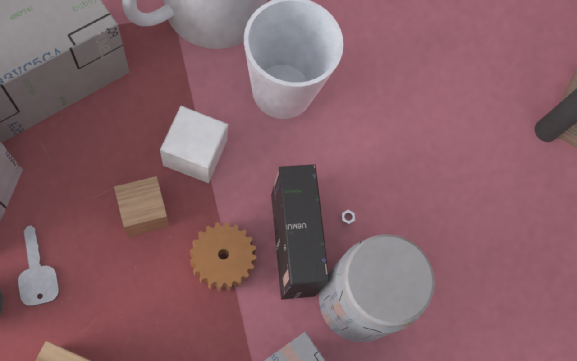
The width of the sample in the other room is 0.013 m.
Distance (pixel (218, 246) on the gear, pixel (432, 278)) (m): 0.16
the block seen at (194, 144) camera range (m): 0.5
